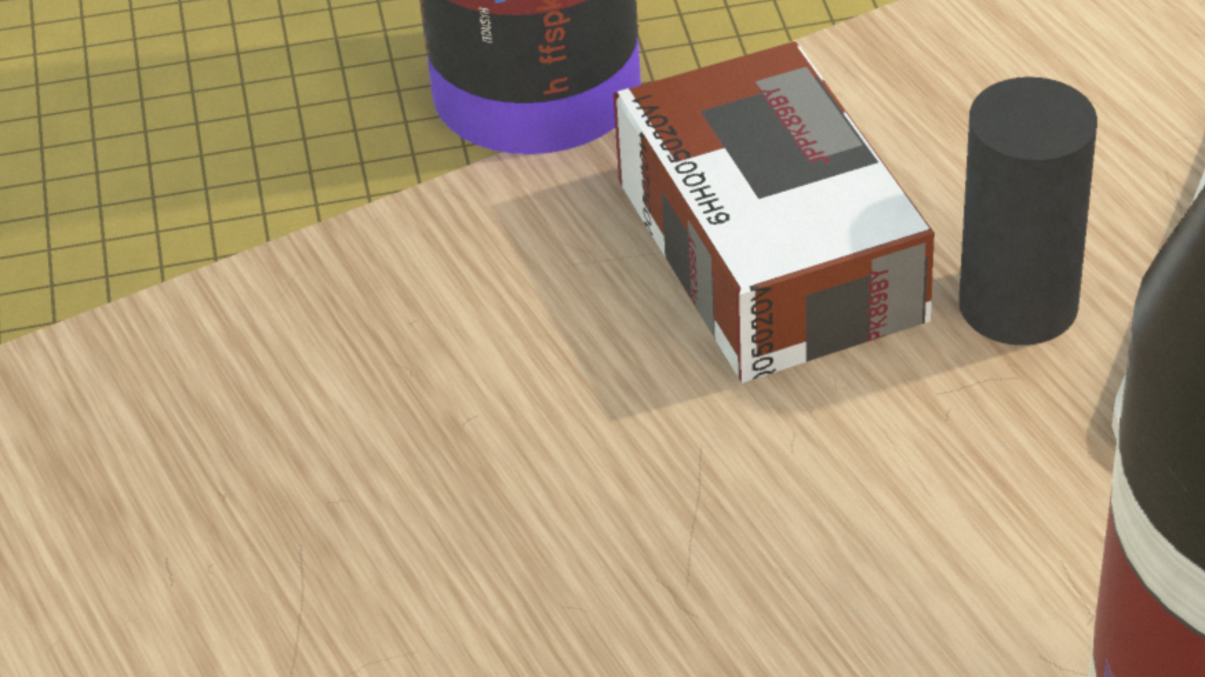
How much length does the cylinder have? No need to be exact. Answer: ~6 cm
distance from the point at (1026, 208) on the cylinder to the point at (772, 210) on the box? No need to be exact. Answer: ~5 cm
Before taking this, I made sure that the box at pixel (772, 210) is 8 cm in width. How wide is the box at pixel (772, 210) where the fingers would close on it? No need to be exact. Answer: 8 cm
